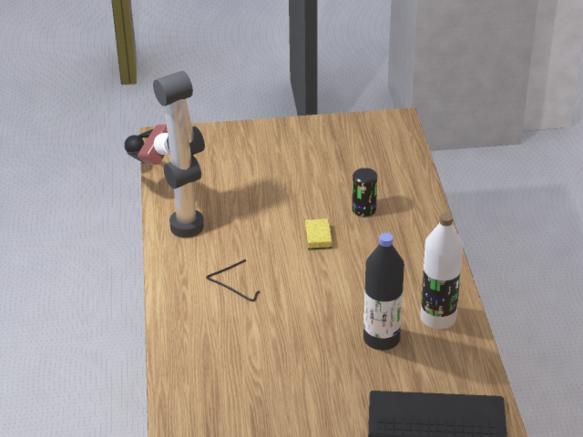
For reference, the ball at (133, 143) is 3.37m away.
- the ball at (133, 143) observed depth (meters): 3.37
